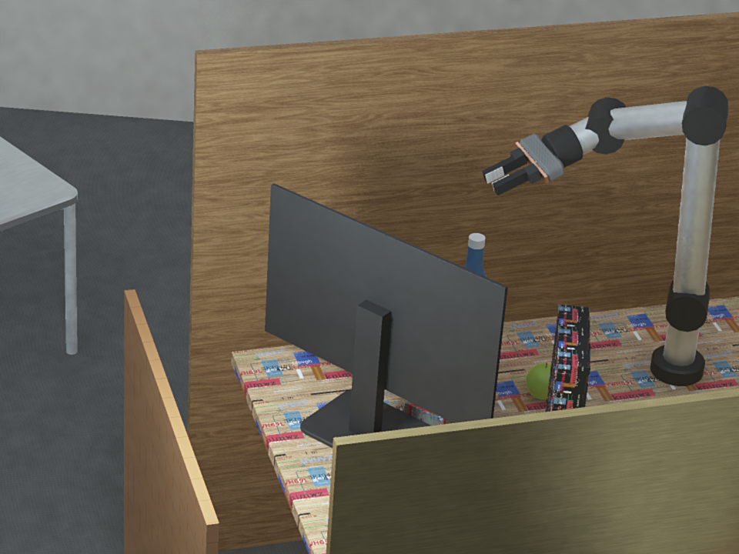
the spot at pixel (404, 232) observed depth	448 cm
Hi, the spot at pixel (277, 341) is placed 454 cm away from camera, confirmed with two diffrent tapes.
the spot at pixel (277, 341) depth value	454 cm
